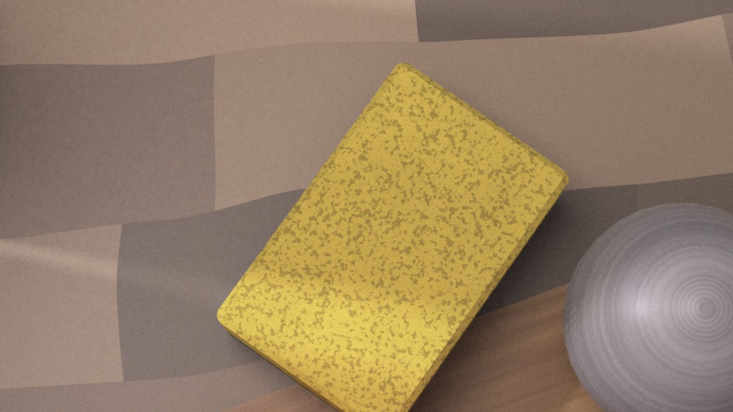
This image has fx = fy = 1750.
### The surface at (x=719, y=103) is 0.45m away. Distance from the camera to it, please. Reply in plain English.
The depth is 0.45m.

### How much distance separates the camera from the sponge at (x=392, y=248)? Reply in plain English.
0.41m.

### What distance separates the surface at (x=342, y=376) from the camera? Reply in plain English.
0.41m.

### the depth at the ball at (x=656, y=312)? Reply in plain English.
Depth: 0.39m.

